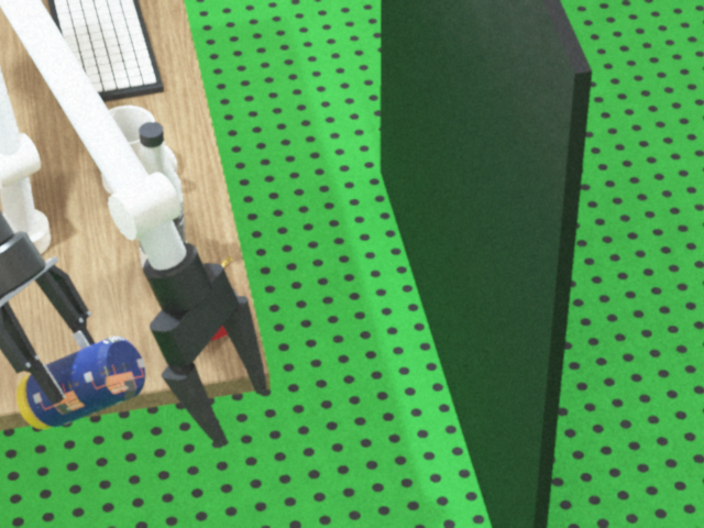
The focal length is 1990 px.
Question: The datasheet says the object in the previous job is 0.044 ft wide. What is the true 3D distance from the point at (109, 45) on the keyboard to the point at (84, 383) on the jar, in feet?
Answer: 3.5

